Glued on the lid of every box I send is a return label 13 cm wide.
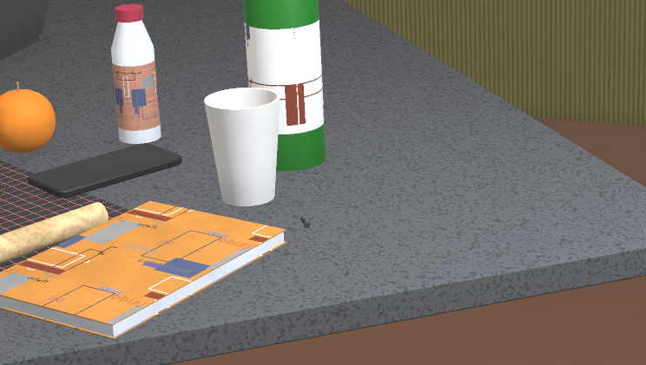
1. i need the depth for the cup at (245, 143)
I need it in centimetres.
160 centimetres
